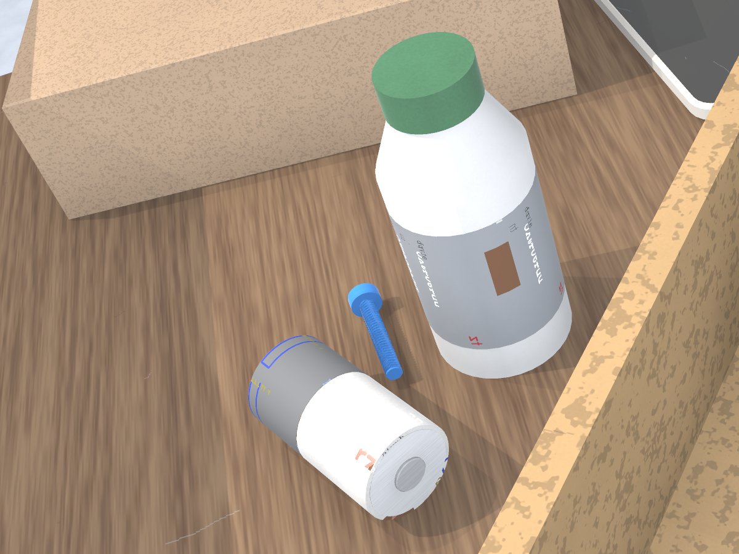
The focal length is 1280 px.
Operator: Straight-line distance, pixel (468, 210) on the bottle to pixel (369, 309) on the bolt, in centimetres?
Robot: approximately 8.9 cm
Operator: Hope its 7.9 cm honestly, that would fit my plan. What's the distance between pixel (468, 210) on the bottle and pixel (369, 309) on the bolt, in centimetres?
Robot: approximately 8.9 cm
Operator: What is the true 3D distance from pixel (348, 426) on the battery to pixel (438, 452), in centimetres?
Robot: approximately 2.9 cm
